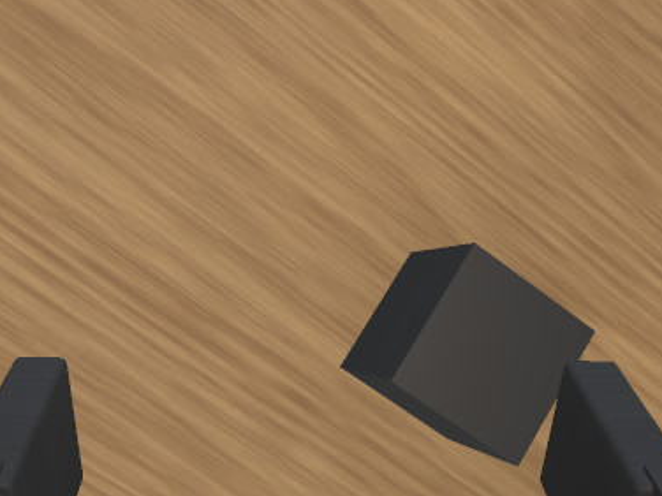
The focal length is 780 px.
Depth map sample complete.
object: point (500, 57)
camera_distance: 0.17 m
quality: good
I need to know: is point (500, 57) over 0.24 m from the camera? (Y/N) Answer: N
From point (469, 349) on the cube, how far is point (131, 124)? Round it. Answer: 0.07 m
